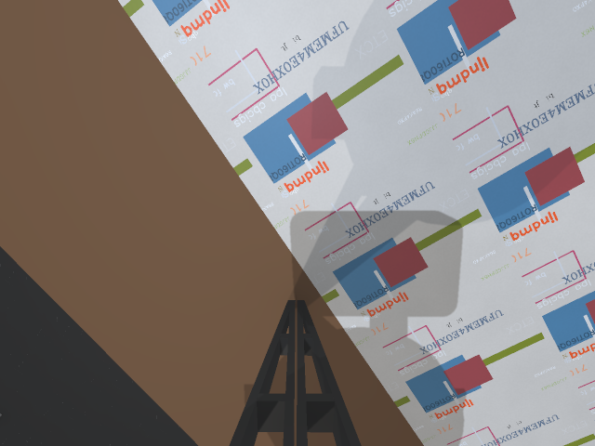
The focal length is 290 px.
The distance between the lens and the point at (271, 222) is 0.115 metres.
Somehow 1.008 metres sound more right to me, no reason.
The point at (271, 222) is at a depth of 0.115 metres.
